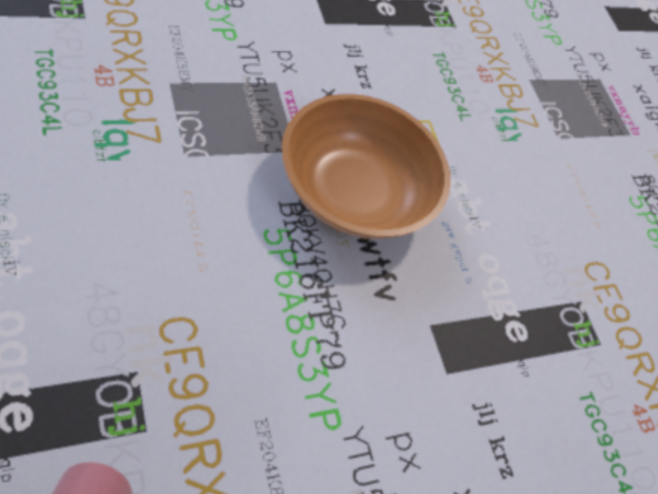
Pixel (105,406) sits 9.8 inches from the camera.
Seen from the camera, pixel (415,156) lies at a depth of 13 inches.
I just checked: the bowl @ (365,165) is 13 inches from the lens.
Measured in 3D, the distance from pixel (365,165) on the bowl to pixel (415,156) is 0.9 inches.
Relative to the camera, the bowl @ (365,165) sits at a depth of 13 inches.
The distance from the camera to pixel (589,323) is 12.6 inches.
